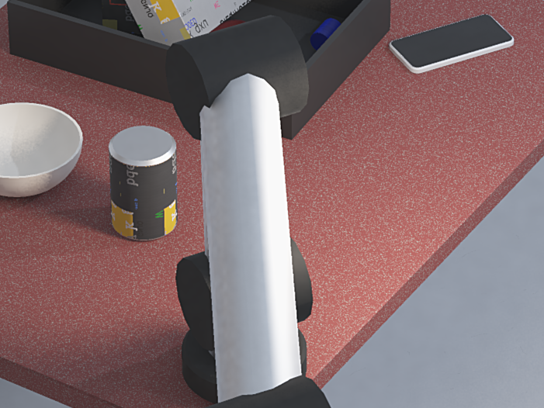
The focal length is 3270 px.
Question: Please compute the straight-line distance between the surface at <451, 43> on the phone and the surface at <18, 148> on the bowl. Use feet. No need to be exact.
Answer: 2

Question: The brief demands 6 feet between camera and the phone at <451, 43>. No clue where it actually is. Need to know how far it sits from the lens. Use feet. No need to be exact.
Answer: 13

